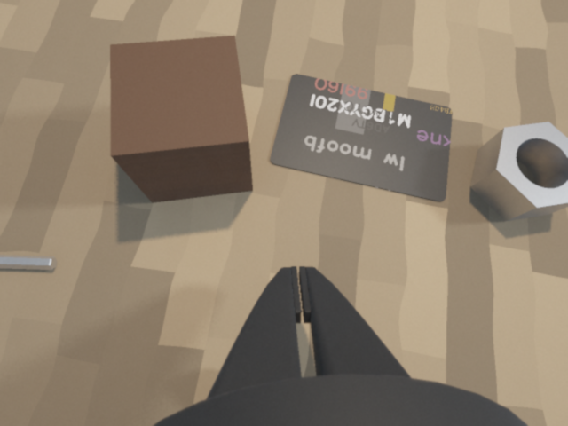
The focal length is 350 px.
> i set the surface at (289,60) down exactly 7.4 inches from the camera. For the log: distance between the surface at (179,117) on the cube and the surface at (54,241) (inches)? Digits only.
3.3
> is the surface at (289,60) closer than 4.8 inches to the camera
No.
